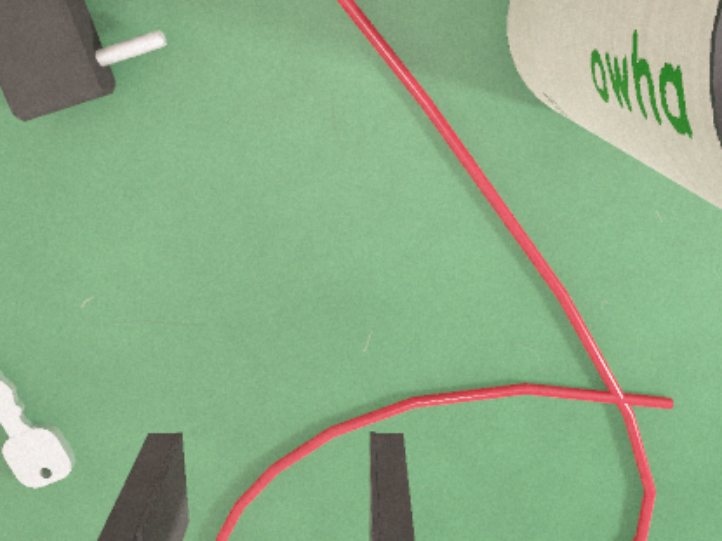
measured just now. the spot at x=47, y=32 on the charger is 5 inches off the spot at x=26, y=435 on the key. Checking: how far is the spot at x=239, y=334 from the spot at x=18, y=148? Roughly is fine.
The 3D distance between the spot at x=239, y=334 and the spot at x=18, y=148 comes to 3 inches.

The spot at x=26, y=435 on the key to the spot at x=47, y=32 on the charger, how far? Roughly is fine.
The Euclidean distance from the spot at x=26, y=435 on the key to the spot at x=47, y=32 on the charger measures 5 inches.

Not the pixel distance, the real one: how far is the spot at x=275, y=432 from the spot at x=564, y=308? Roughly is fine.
The 3D distance between the spot at x=275, y=432 and the spot at x=564, y=308 comes to 4 inches.

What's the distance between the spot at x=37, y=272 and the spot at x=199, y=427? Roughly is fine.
Between the spot at x=37, y=272 and the spot at x=199, y=427, the distance is 3 inches.

